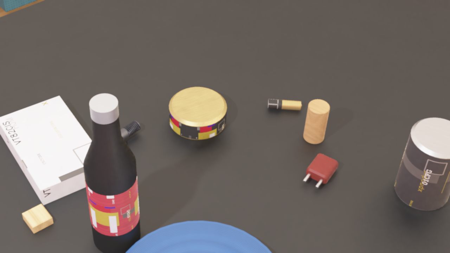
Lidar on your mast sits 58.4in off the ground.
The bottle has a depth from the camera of 31.8in.
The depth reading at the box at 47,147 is 38.9in.
